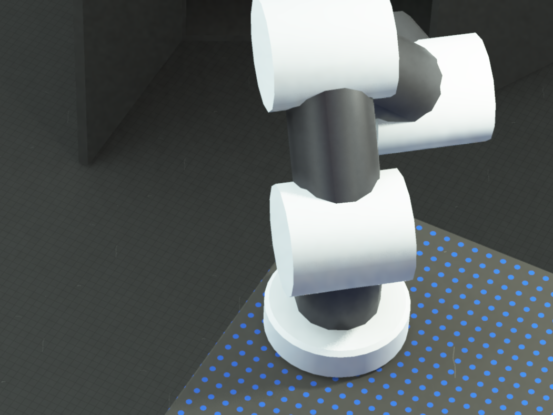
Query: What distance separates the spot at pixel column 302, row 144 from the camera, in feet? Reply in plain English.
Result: Around 7 ft.
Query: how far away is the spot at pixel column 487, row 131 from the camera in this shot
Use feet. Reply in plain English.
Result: Its depth is about 8 ft.
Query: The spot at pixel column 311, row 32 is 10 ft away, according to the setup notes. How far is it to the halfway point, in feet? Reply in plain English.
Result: That would be 5 ft.
